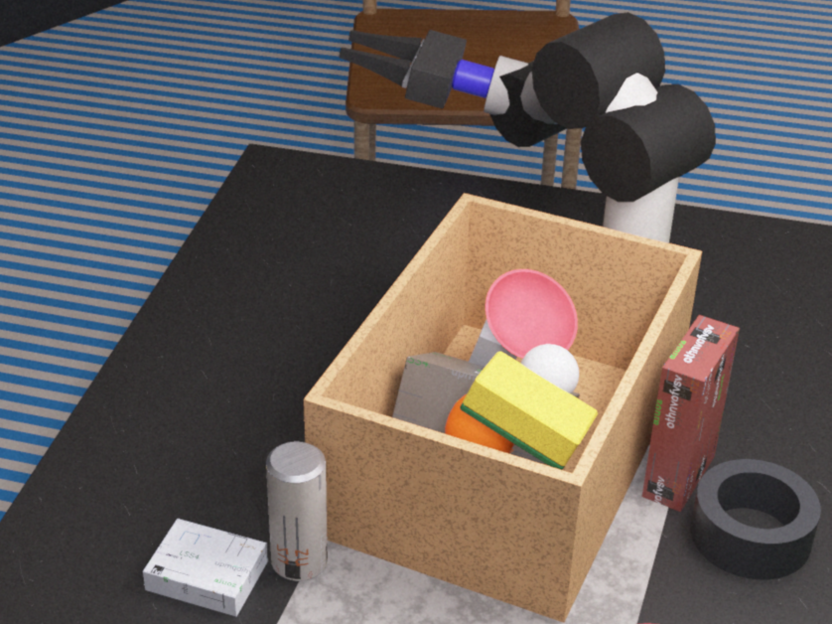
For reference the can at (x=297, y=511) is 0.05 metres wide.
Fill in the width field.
0.05 metres.
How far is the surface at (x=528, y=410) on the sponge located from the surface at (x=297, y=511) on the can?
0.22 metres.
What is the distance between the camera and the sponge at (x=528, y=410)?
1.28 metres.
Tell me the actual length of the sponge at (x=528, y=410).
0.1 metres.
